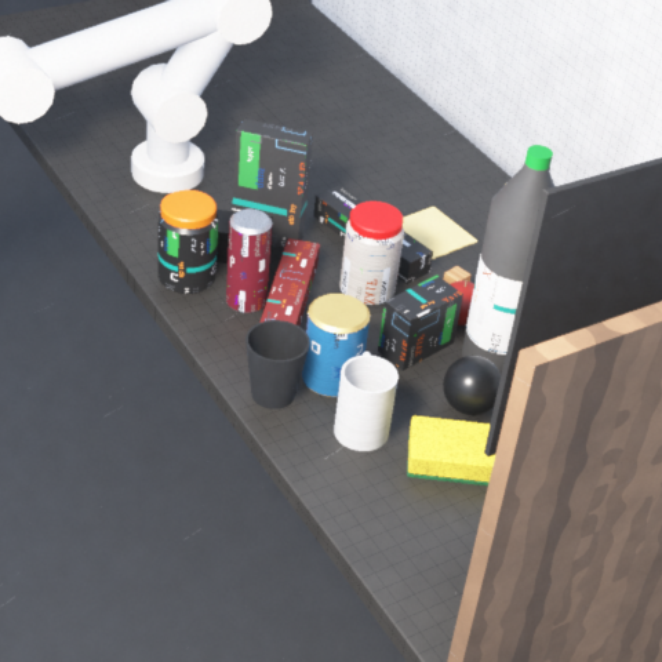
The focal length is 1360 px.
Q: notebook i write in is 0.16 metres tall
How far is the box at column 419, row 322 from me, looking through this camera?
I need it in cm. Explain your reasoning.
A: Actual size ≈ 11.9 cm
Edges: (378, 344), (460, 300)
Apparent size = sqrt((460 - 378)^2 + (344 - 300)^2) = 93 px
Depth = focal length * actual size / apparent size = 1360 * 11.9 / 93 = 174.0 cm
